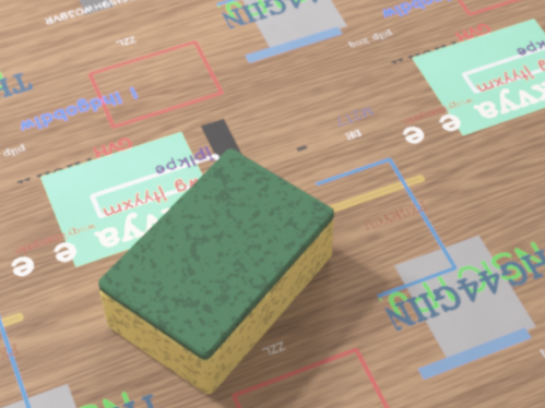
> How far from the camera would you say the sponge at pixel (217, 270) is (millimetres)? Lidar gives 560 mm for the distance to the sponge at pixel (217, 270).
560 mm.
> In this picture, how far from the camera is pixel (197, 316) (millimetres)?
546 mm.
